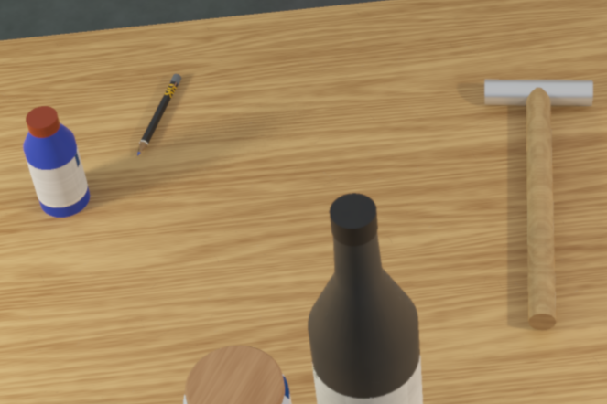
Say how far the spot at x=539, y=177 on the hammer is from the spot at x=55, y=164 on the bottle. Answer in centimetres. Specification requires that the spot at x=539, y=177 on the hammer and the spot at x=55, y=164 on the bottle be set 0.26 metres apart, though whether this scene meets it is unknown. Looks like 46.4 cm.
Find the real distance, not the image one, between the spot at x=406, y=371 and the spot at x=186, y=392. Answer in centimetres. It's about 26.2 cm.
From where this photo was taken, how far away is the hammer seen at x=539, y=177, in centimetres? Roughly 149.1 cm from the viewpoint.
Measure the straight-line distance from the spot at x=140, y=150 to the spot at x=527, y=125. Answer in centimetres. 39.4 cm or so.
